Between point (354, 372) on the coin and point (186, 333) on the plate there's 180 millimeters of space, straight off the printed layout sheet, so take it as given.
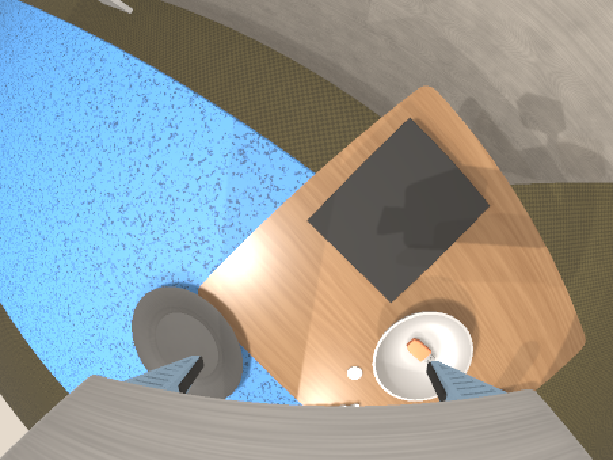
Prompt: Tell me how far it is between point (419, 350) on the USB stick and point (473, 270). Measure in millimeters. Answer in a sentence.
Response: Taking depth into account, point (419, 350) on the USB stick and point (473, 270) are 89 mm apart.

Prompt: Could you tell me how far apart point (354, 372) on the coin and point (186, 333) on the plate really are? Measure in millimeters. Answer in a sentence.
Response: Measured point to point, point (354, 372) on the coin and point (186, 333) on the plate are 180 mm apart.

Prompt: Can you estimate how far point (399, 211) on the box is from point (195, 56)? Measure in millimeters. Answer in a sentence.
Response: From point (399, 211) on the box to point (195, 56) it is 1143 mm.

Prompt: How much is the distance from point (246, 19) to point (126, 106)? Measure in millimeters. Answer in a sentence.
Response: In the real scene, point (246, 19) and point (126, 106) are separated by 734 mm, point to point.

